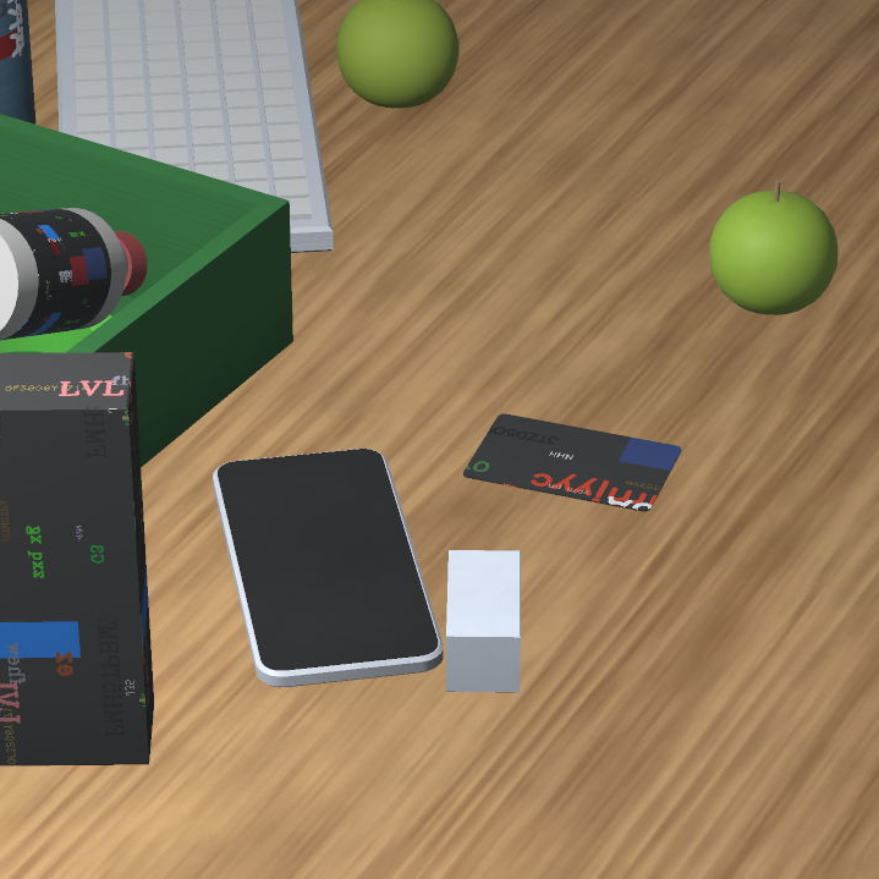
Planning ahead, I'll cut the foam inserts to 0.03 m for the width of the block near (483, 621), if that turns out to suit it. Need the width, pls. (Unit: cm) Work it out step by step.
Depth ≈ 145.0 cm
Endpoints: (446, 621), (520, 621)
Apparent size = 520 − 446 = 74 px
Focal length ≈ 3610 px
Actual size = depth × apparent size / focal length = 145.0 × 74 / 3610 = 3.0 cm
